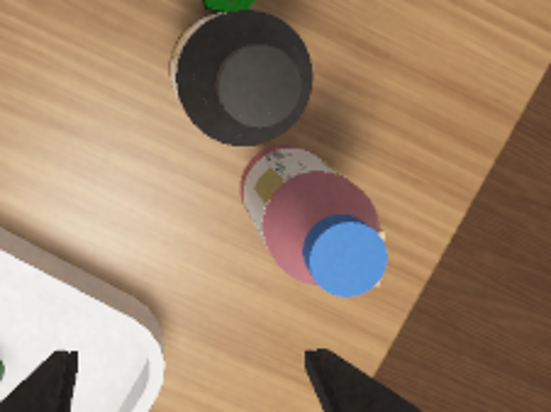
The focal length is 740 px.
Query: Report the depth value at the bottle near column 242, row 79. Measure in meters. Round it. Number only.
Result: 0.27
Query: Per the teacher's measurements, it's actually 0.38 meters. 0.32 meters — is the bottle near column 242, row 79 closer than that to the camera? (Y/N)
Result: N
